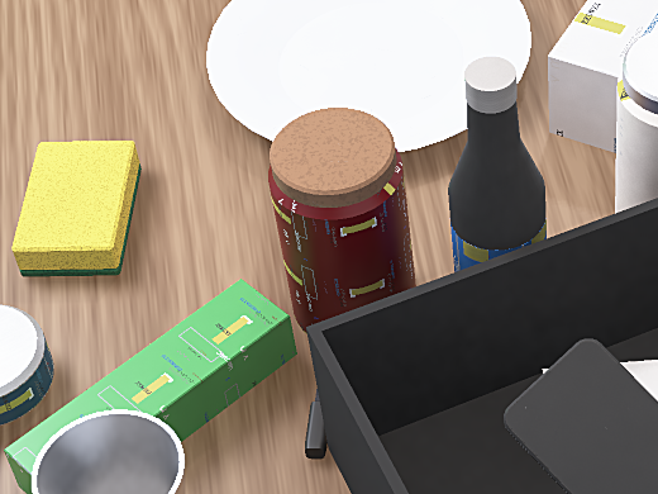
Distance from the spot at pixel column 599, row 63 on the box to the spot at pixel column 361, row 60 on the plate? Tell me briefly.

About 0.22 meters, straight-line.

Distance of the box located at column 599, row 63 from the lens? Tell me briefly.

The camera is 1.27 meters from the box located at column 599, row 63.

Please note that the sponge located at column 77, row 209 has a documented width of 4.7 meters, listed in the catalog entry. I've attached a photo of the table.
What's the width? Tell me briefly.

4.7 meters can't be right. It looks like about 0.08 meters.

